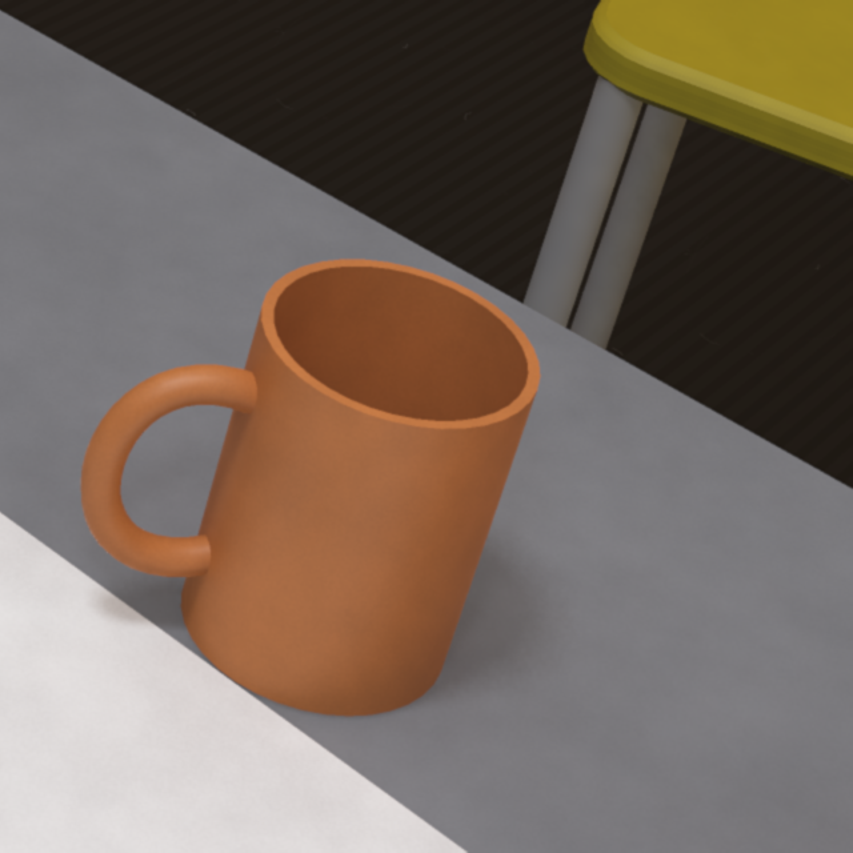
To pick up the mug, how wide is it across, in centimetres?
9.7 centimeters

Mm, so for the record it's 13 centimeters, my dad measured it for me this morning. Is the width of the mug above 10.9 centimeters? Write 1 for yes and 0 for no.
1

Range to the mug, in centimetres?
110.6 centimeters

